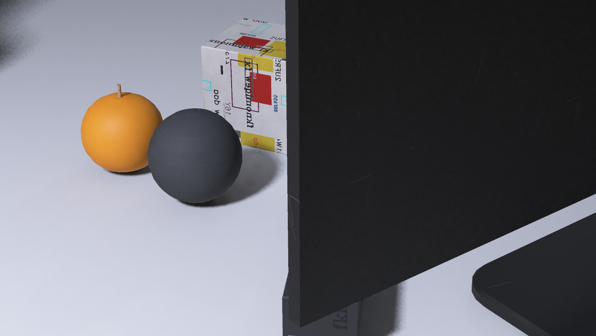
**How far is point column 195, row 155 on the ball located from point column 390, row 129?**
About 0.297 m.

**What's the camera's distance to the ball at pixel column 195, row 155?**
About 0.714 m.

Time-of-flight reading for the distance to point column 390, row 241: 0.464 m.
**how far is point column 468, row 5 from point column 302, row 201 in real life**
About 0.105 m.

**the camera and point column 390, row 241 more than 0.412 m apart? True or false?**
True.

